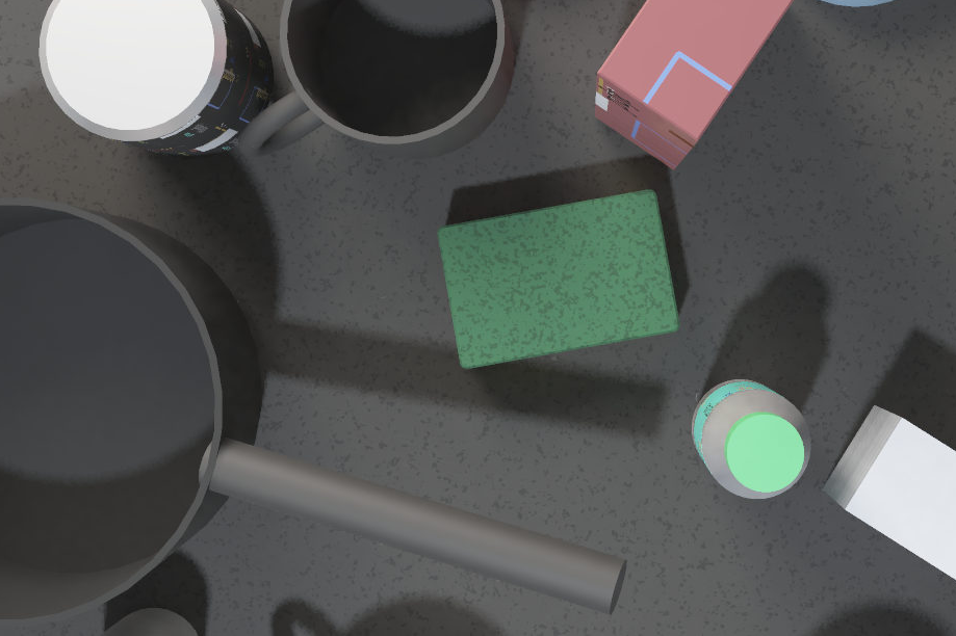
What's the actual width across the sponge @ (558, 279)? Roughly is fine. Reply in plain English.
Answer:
6 centimetres, roughly.
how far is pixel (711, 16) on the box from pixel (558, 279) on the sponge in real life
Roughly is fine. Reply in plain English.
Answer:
About 18 centimetres apart.
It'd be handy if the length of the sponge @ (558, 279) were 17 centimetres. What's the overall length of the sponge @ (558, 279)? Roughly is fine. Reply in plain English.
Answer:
10 centimetres.
